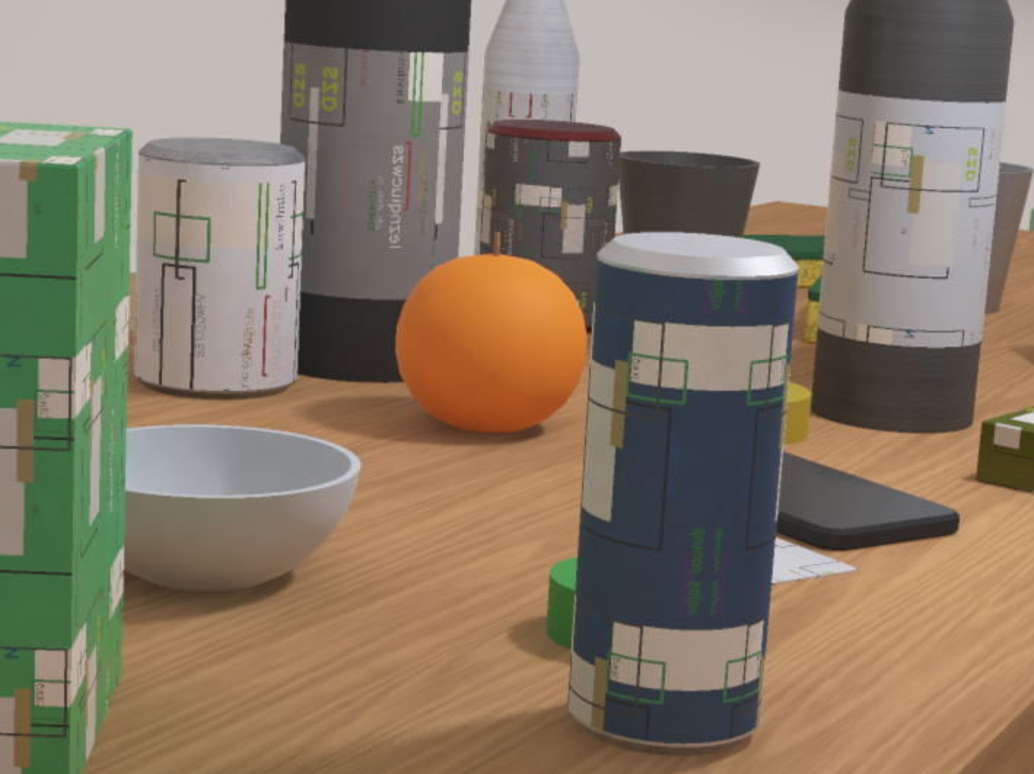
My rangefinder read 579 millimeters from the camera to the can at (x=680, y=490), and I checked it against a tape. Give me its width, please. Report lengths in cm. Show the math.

Distance = 57.9 cm, as given
Edges: (582, 486), (778, 502)
Span in pixels = √((778 - 582)² + (502 - 486)²) = 197 px
Focal length ≈ 2200 px
Actual span = distance × span in pixels / focal length = 57.9 × 197 / 2200 = 5.2 cm
